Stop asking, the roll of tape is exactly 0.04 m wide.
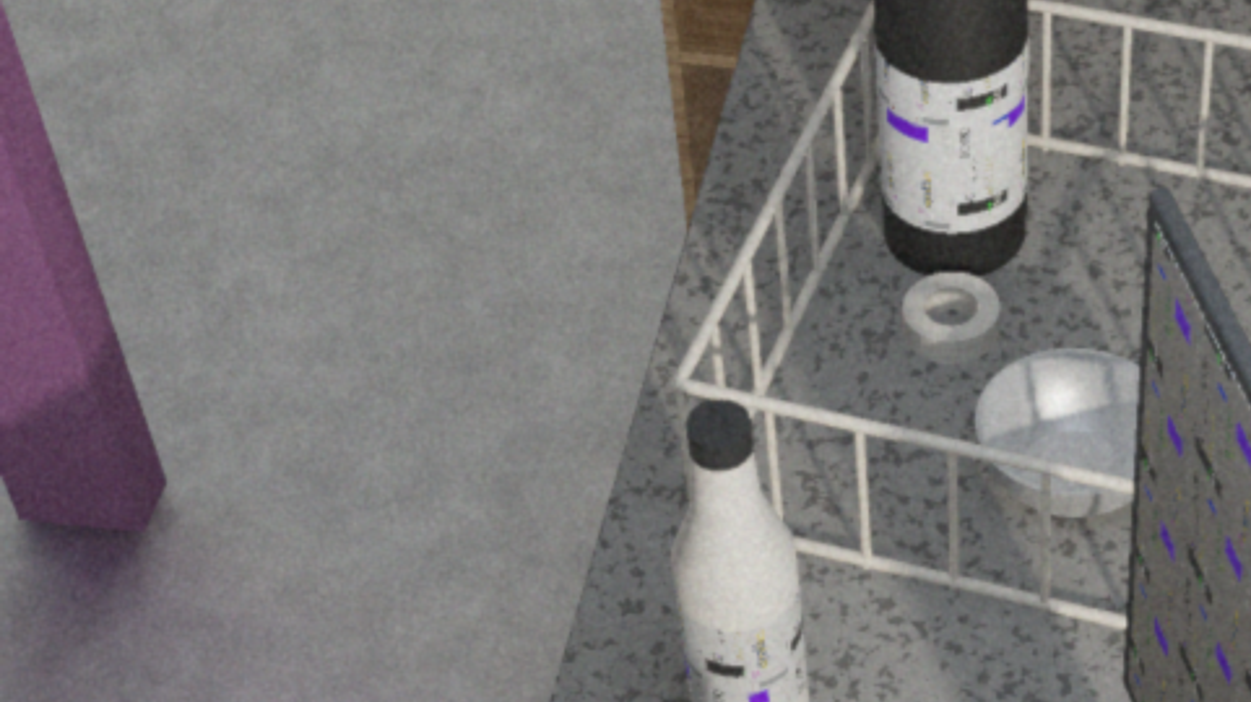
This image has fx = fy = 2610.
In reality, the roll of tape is 0.04 m wide.
